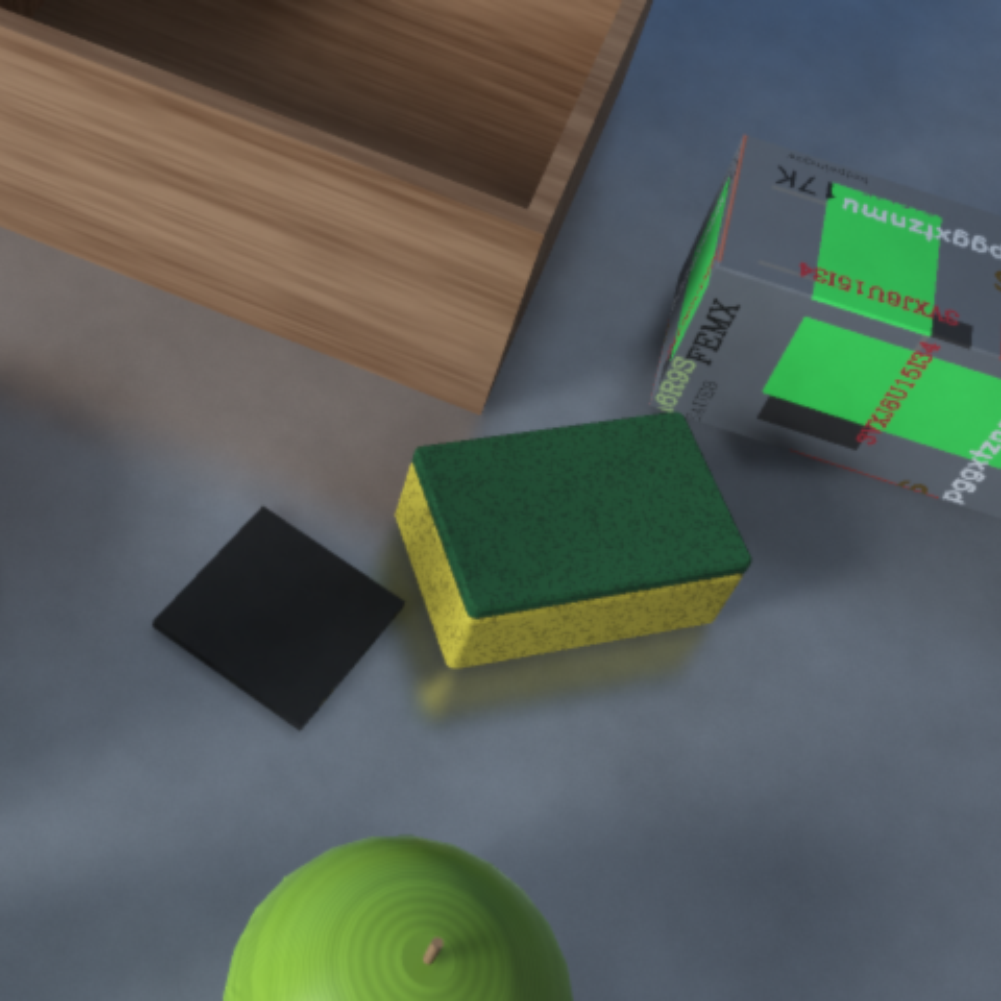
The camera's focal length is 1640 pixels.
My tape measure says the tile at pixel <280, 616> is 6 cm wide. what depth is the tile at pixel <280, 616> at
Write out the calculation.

Real size = 6.0 cm (from the question)
Endpoints: (206, 563), (352, 666)
Size in pixels = sqrt((352 - 206)^2 + (666 - 563)^2) = 179 px
Depth = focal length * real size / size in pixels = 1640 * 6.0 / 179 = 55.0 cm
